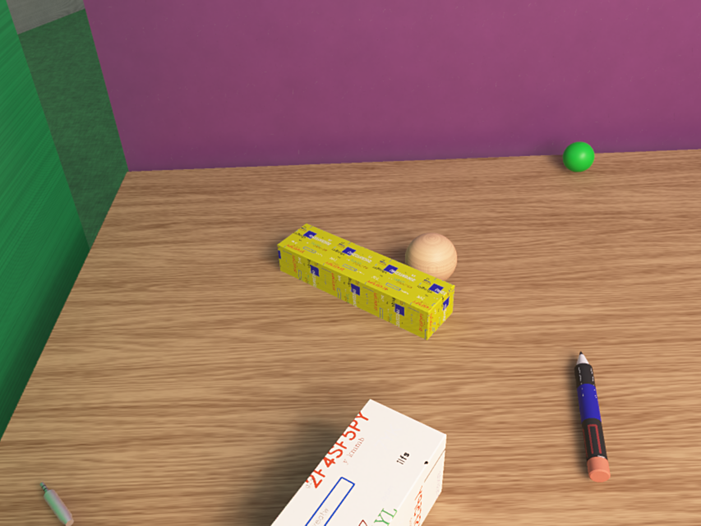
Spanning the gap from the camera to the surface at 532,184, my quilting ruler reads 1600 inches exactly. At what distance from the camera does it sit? 1600 inches can't be right. It looks like about 34.4 inches.
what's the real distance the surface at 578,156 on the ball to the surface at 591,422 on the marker Straight line: 16.7 inches.
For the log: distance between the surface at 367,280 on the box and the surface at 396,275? Just about 1.2 inches.
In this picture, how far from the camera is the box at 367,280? Estimated at 26.4 inches.
